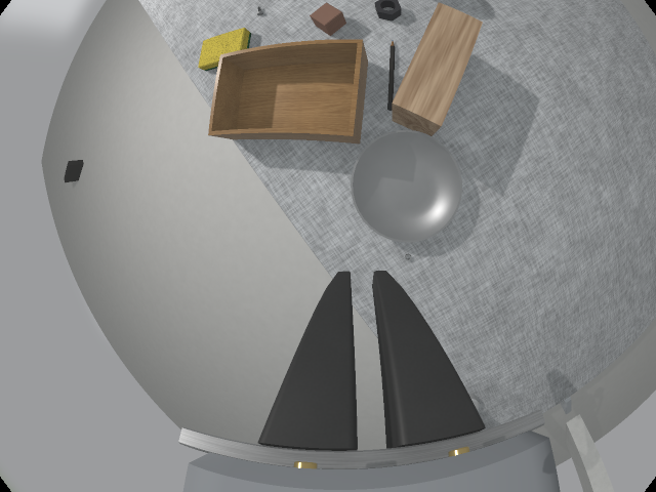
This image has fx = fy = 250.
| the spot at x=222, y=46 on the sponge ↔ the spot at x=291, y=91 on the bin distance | 18 centimeters |
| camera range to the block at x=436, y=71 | 22 centimeters |
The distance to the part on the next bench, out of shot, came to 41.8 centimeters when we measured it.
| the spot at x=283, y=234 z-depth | 137.3 centimeters |
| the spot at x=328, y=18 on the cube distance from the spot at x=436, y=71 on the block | 19.9 centimeters |
